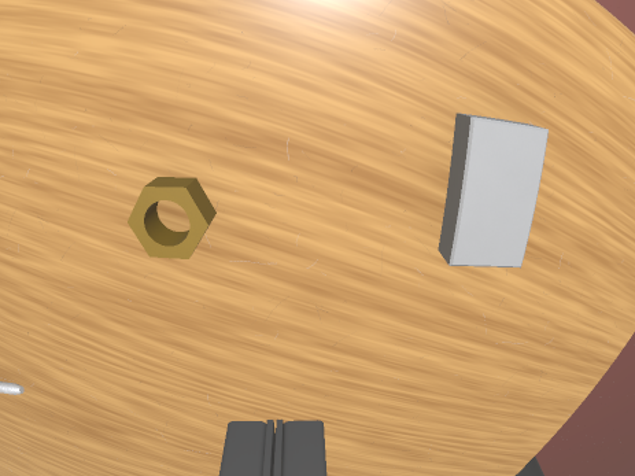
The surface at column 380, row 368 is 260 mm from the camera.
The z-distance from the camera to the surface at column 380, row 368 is 260 mm.
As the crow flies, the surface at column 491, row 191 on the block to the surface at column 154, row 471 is 354 mm.
